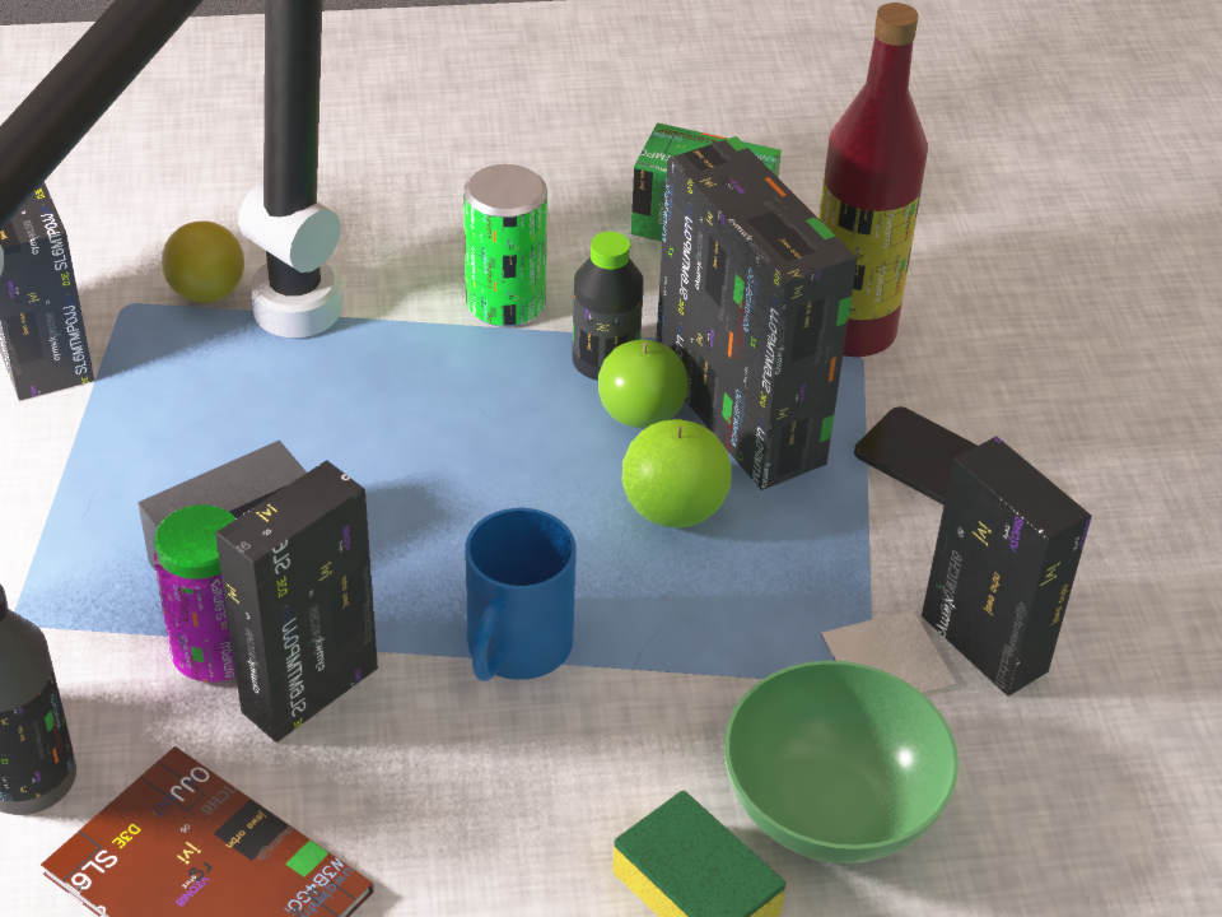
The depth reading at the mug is 1.43 meters.
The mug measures 0.07 meters across.
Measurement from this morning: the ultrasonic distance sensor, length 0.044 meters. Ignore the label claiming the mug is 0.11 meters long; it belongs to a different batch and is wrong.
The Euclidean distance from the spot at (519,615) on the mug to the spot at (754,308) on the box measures 0.29 meters.
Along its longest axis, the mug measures 0.12 meters.
